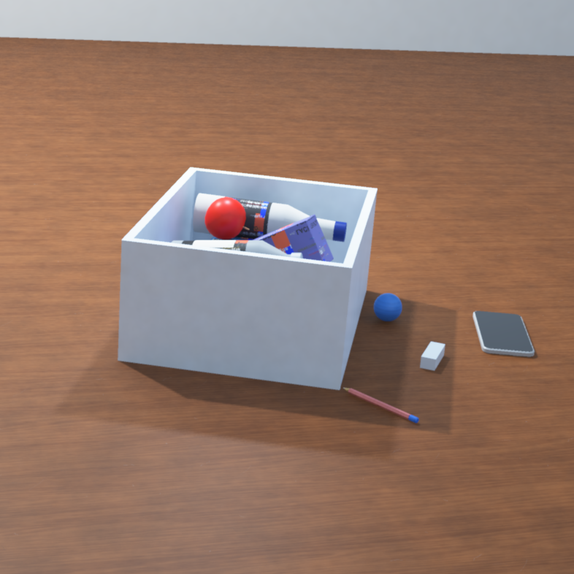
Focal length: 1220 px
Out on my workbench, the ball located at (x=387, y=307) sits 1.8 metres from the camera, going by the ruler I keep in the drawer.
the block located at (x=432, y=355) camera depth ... 1.67 metres
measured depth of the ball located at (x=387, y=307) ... 1.8 metres
